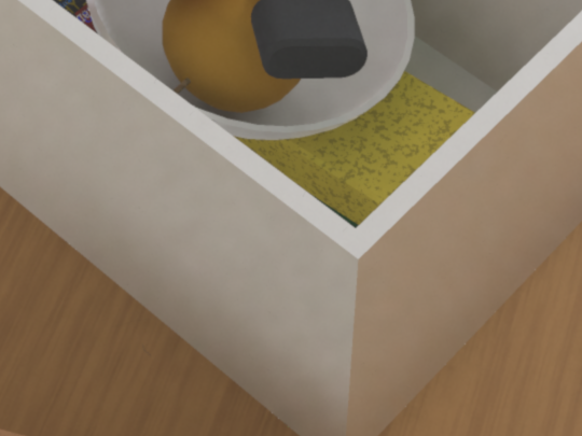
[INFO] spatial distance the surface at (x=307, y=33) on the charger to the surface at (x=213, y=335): 13cm
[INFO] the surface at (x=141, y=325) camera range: 67cm
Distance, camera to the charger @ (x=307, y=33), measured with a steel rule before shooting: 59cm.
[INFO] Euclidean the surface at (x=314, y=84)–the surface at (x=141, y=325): 13cm
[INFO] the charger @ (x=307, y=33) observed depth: 59cm
